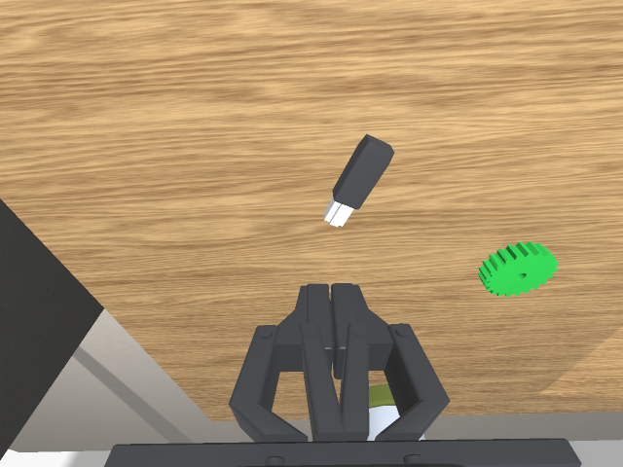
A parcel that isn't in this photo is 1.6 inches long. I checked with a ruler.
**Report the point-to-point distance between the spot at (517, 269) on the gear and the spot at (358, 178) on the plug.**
About 5.1 inches.

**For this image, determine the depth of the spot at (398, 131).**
Maybe 5.1 inches.

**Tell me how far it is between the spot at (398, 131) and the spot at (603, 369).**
14.9 inches

